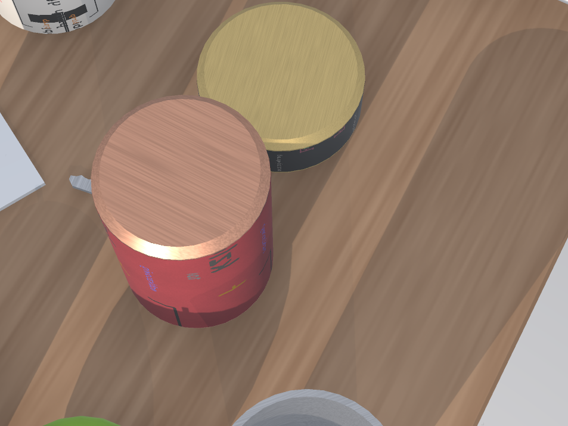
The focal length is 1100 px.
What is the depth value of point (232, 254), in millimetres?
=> 453 mm.
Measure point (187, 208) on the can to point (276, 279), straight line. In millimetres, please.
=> 116 mm.
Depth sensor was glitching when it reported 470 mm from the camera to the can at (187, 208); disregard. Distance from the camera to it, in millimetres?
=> 442 mm.
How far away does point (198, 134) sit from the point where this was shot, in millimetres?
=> 454 mm.
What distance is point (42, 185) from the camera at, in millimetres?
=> 564 mm.
